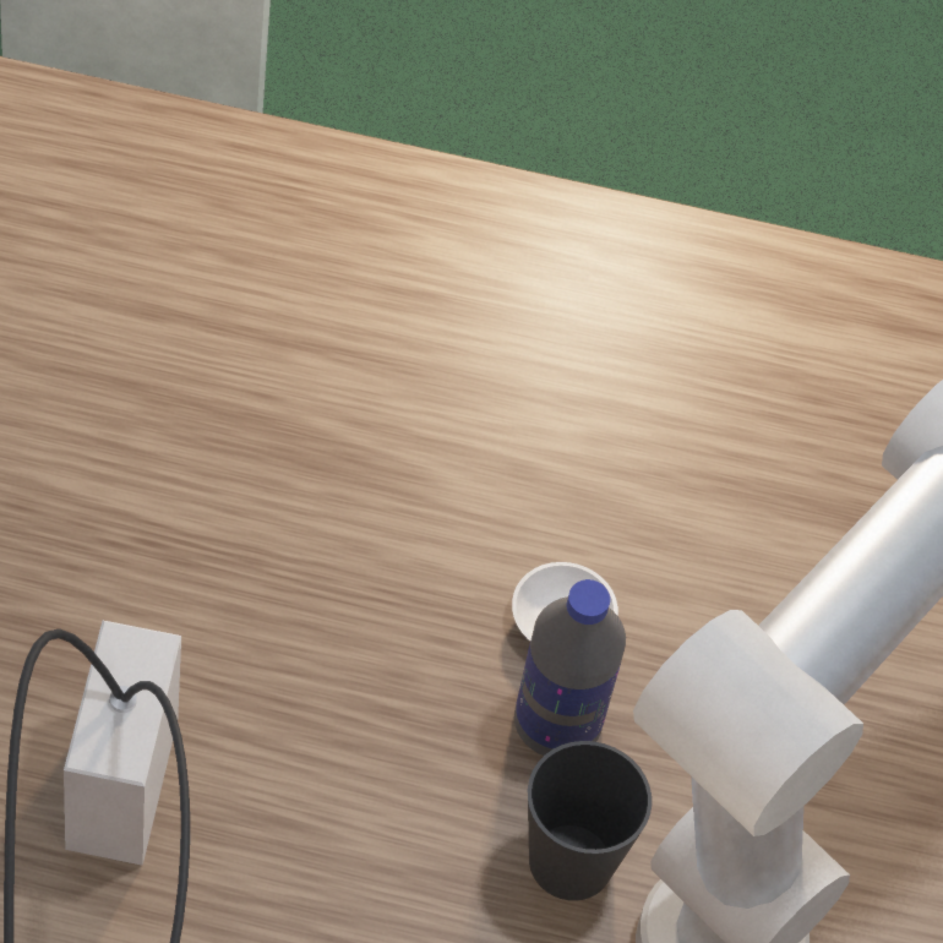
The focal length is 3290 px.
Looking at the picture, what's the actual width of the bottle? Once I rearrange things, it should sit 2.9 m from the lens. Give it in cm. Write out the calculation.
Depth ~ 239.7 cm
Edges: (527, 657), (615, 679)
Span in pixels = sqrt((615 - 527)**2 + (679 - 657)**2) = 91 px
True span = depth * span in pixels / focal length = 239.7 * 91 / 3290 = 6.6 cm
